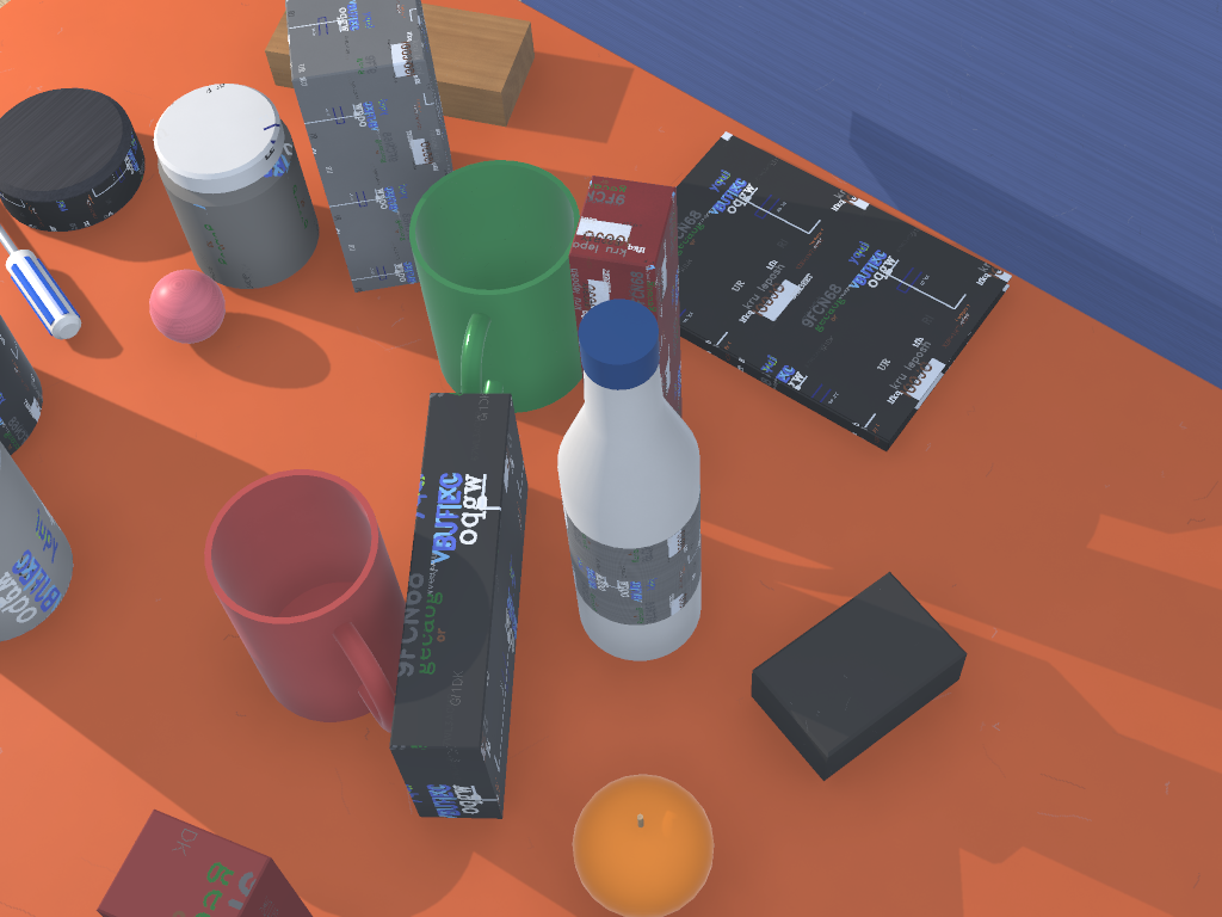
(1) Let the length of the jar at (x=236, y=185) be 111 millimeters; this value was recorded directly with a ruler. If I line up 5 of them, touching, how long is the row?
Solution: 555 millimeters
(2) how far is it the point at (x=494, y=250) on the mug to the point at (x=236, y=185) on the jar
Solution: 137 millimeters
